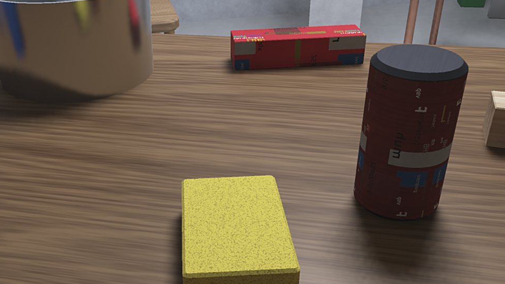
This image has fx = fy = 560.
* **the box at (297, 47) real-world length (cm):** 17.1
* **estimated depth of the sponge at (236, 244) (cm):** 36.8
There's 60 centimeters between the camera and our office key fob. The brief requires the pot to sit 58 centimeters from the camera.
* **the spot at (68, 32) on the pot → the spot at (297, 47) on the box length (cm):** 28.3
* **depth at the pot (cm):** 59.9
